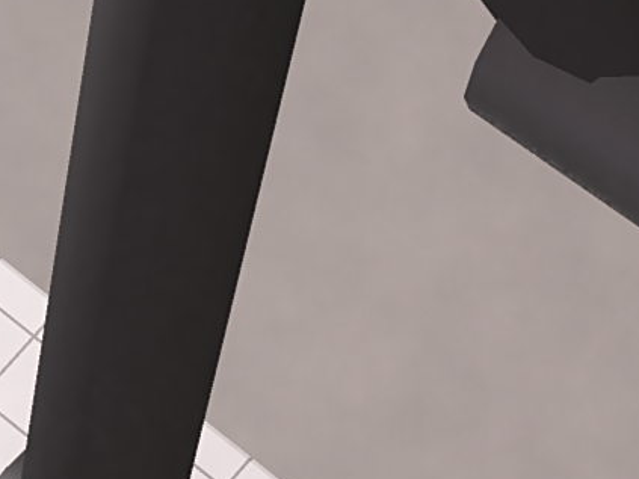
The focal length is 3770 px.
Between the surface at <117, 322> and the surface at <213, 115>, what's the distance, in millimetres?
119 mm
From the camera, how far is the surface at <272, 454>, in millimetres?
2111 mm
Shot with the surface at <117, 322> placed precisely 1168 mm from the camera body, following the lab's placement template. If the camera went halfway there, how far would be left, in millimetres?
584 mm
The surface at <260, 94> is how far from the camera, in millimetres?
1061 mm
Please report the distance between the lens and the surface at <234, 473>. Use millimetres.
1537 mm
